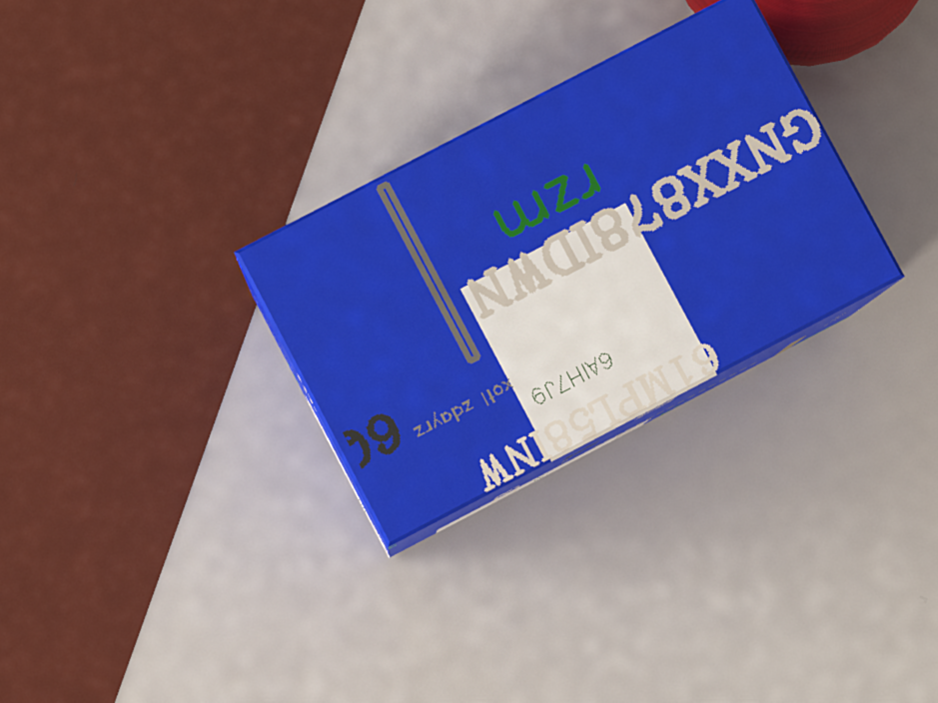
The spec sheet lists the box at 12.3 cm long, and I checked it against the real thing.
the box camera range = 67 cm
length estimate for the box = 12.3 cm
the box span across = 7.2 cm
